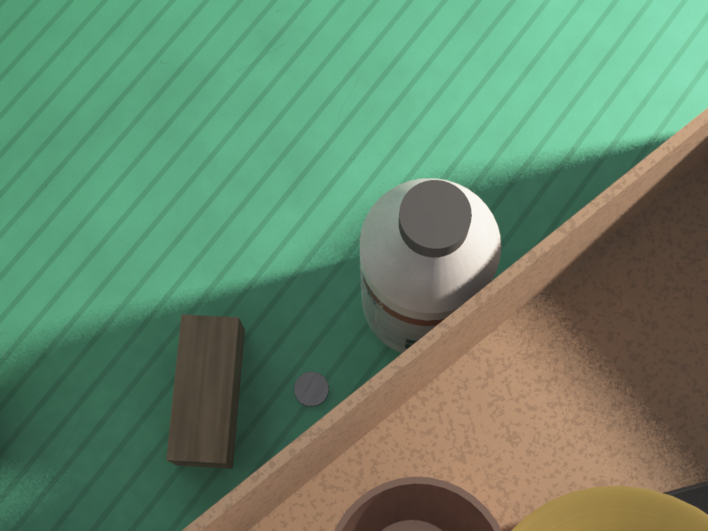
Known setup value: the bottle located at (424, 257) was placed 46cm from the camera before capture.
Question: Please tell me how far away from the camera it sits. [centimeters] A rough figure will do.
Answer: 46cm.

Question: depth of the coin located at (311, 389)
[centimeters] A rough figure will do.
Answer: 57cm.

